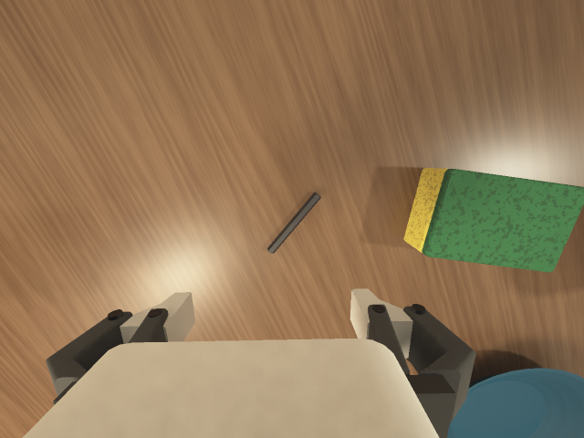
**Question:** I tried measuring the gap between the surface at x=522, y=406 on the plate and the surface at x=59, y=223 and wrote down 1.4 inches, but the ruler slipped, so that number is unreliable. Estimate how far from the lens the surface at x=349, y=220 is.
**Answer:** Roughly 6.9 inches.

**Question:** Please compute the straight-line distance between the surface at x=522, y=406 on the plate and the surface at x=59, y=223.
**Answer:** Roughly 17.6 inches.

